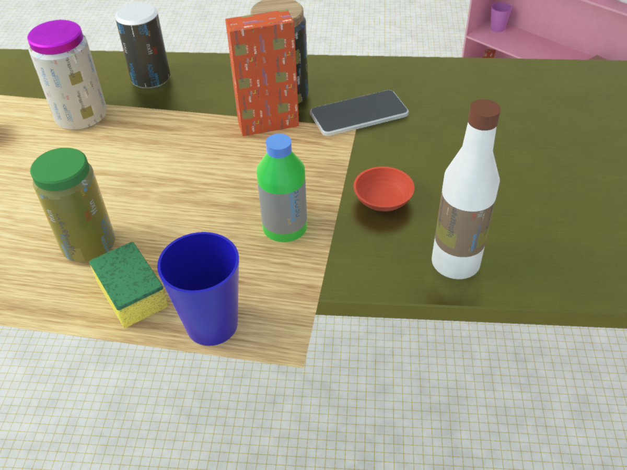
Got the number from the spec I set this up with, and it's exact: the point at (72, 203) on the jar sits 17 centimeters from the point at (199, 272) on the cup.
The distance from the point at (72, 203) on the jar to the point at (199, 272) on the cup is 17 centimeters.
